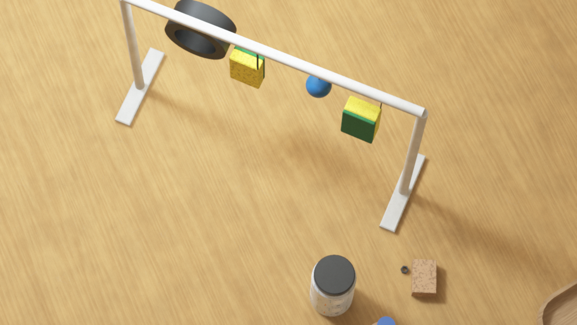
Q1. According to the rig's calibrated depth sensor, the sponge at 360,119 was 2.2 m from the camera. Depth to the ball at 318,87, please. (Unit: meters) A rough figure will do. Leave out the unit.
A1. 2.2

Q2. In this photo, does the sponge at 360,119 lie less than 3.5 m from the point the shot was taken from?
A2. Yes.

